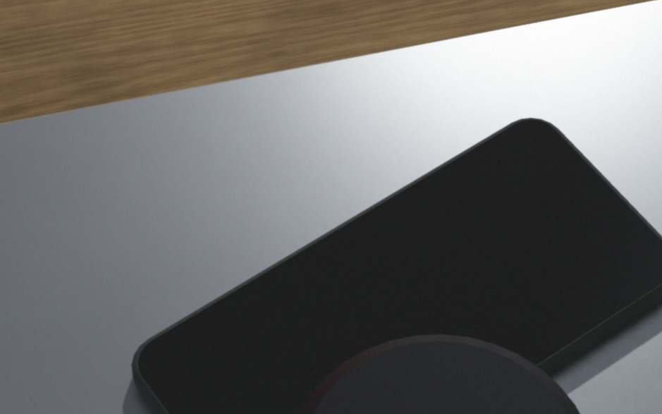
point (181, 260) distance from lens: 55.6 cm
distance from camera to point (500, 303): 53.6 cm
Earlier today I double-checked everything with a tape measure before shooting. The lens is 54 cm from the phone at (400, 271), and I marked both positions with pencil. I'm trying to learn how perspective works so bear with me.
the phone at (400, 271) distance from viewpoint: 54 cm
